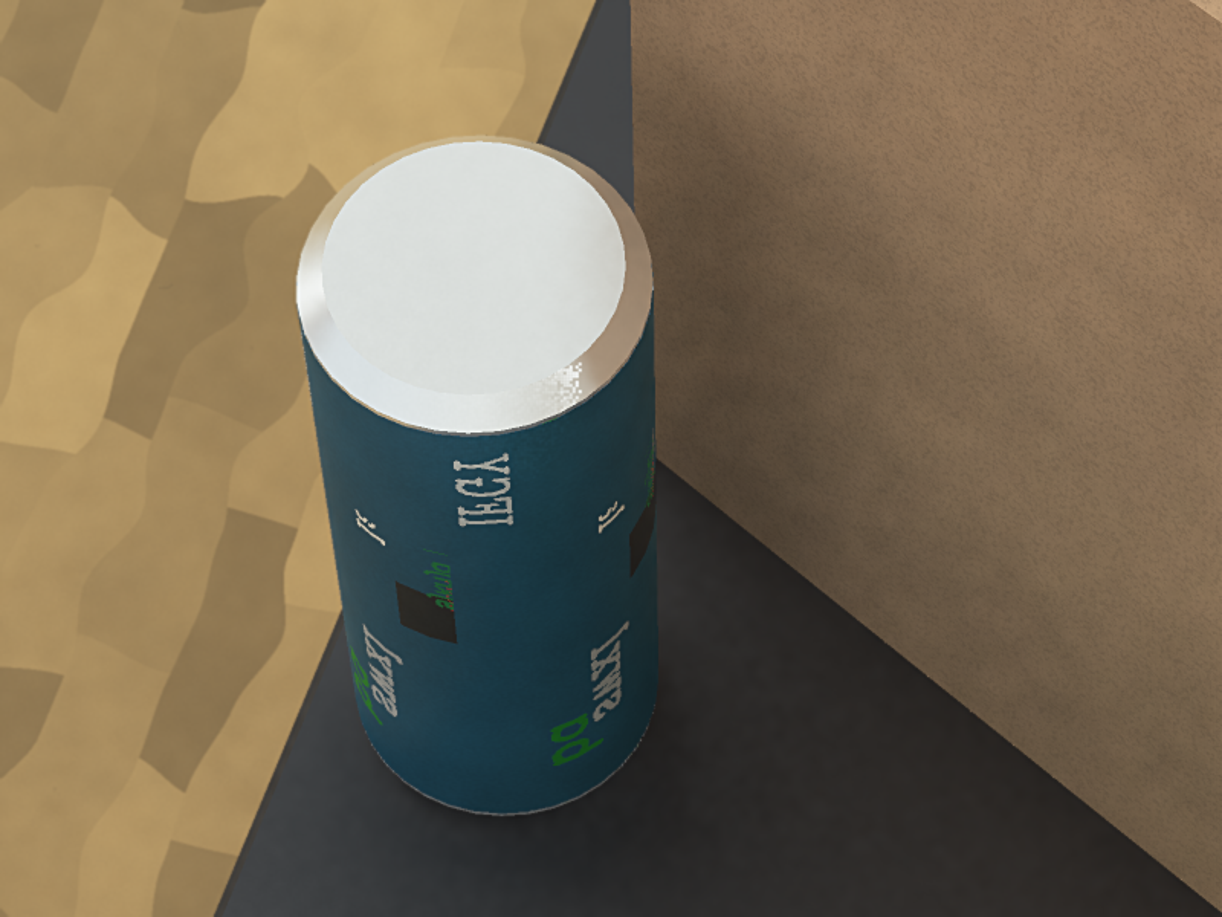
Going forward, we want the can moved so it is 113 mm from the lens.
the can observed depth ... 598 mm
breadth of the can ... 52 mm
